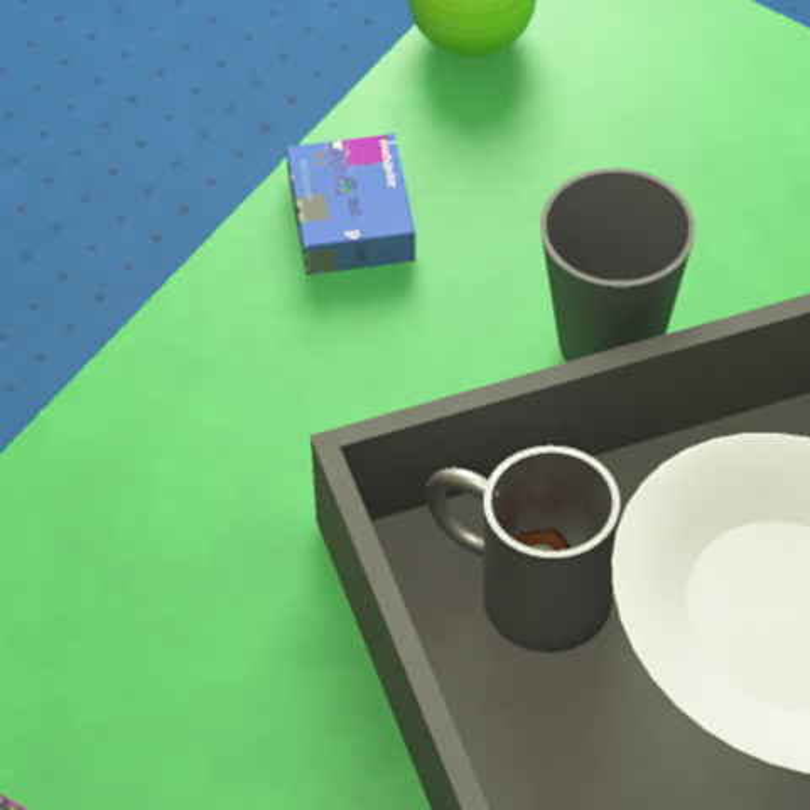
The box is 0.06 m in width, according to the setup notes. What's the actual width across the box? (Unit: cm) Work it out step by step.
True size = 6.0 cm (given)
So the width is 6.0 cm.
